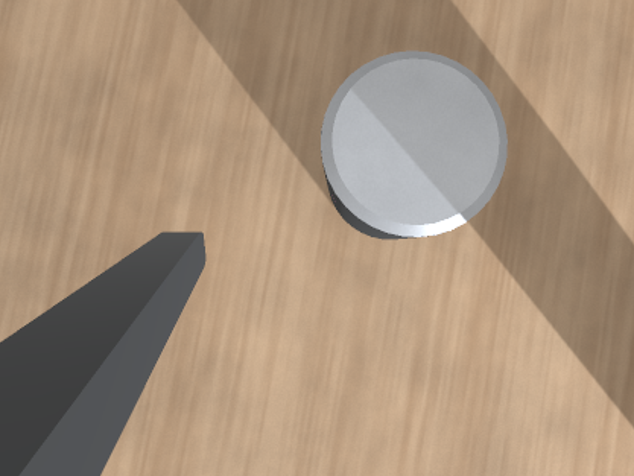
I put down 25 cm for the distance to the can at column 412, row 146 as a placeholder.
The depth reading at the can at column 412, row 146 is 21 cm.
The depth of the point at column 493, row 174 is 20.9 cm.
